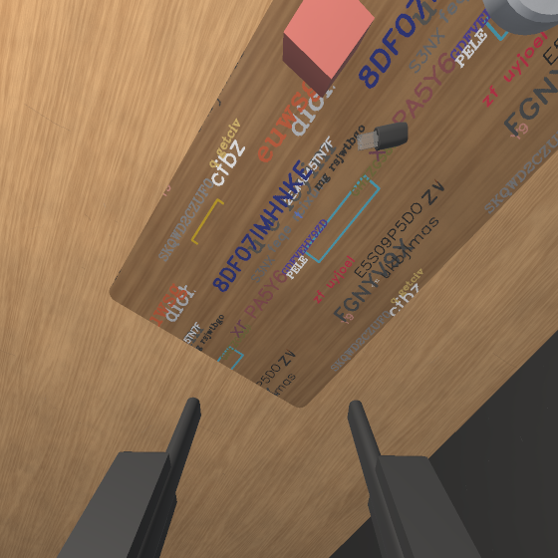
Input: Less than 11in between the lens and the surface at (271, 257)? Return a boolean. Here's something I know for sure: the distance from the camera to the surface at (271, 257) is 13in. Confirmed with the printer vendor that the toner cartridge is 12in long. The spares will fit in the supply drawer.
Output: False
